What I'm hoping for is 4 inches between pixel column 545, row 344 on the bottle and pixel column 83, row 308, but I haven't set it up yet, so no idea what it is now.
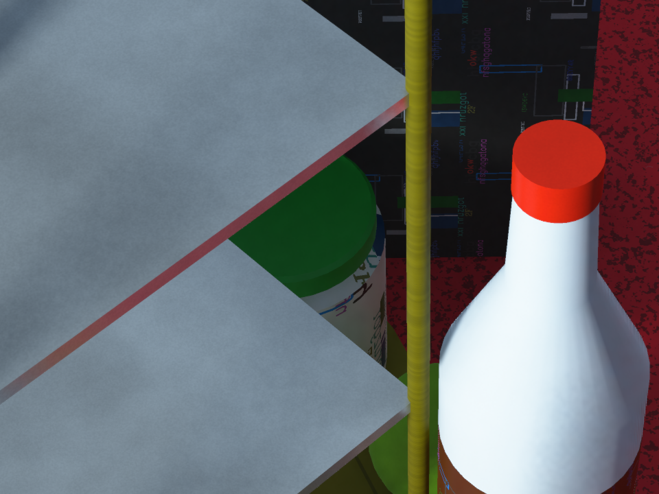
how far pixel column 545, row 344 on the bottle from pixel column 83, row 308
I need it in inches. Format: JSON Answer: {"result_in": 7.5}
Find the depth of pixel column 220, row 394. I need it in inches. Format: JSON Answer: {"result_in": 33.6}
